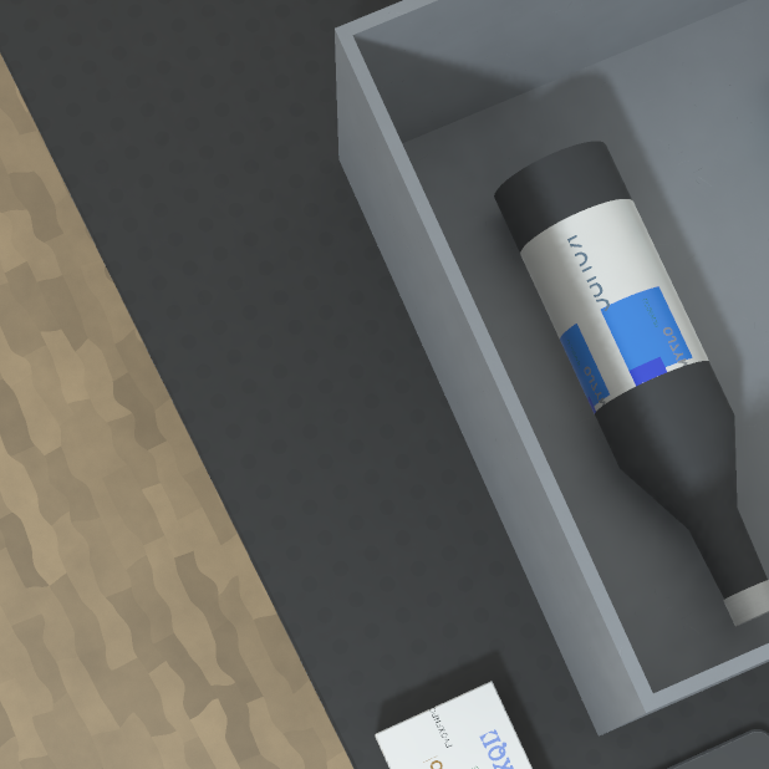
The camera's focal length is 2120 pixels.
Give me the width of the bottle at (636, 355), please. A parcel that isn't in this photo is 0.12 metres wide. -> The span of the bottle at (636, 355) from edge to edge is 0.08 metres.
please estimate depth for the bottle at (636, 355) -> The z-distance from the camera to the bottle at (636, 355) is 1.26 metres.
